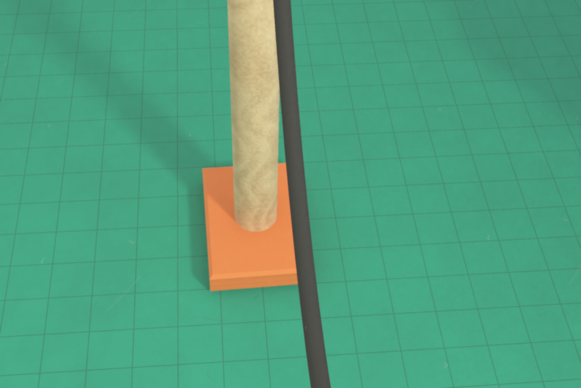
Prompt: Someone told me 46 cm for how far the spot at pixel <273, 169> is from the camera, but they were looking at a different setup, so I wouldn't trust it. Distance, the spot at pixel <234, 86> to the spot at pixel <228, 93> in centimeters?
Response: ~18.4 centimetres

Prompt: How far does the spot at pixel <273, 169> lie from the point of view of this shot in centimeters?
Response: ~49.5 centimetres

